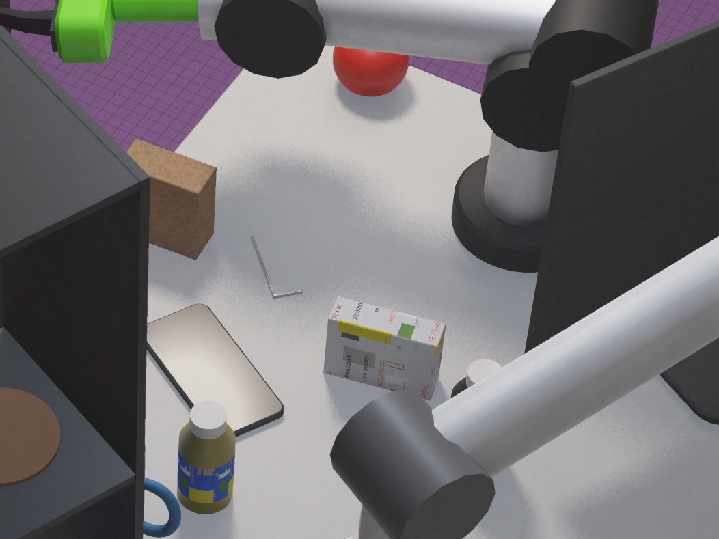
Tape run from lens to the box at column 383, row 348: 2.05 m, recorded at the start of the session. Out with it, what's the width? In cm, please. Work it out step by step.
Distance ~ 205.0 cm (your figure)
Edges: (327, 333), (440, 362)
Size in the image = sqrt((440 - 327)**2 + (362 - 333)**2) = 117 px
Focal length ~ 2850 px
Actual size = distance * size in the image / focal length = 205.0 * 117 / 2850 = 8.4 cm
